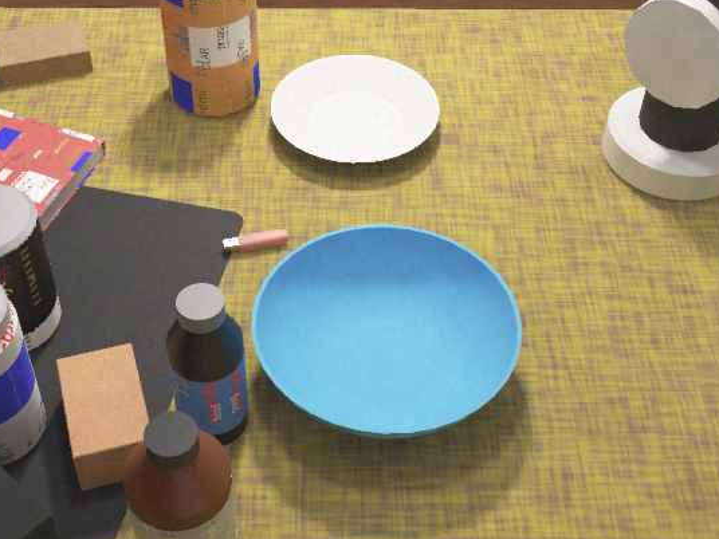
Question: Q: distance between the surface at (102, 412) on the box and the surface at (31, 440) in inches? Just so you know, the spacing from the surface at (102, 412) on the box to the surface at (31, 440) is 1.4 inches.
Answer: 1.4

